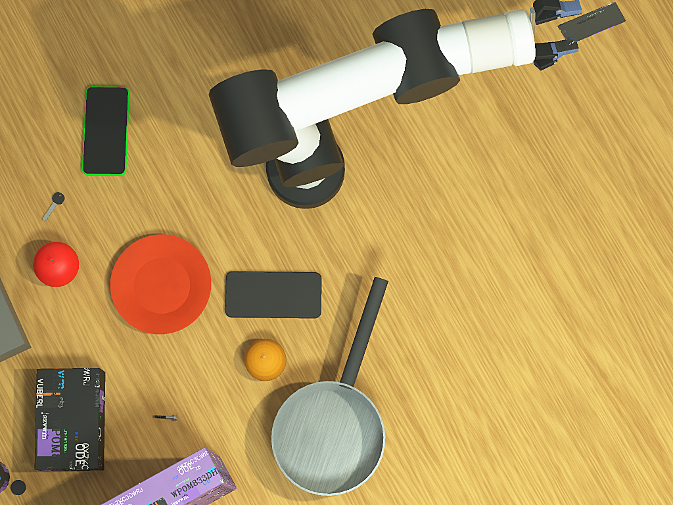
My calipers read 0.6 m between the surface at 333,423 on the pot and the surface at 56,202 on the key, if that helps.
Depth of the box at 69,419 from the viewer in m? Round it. 2.6 m.
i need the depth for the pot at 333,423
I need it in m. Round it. 2.7 m.
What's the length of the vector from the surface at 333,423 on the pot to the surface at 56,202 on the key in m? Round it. 0.6 m.
